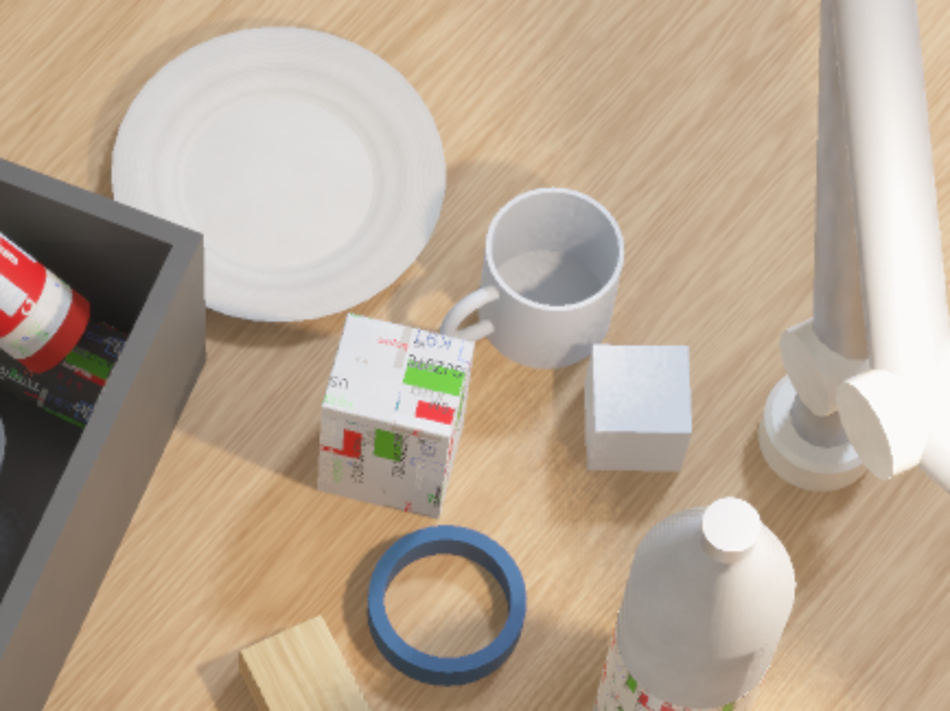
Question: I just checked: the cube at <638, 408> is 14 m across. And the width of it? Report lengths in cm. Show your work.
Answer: 14 m can't be right, so I'll go by the picture.
Depth ~ 212.4 cm
Endpoints: (585, 408), (690, 408)
Size in pixels = 690 - 585 = 105 px
Focal length ~ 3540 px
Physical size = depth * size in pixels / focal length = 212.4 * 105 / 3540 = 6.3 cm
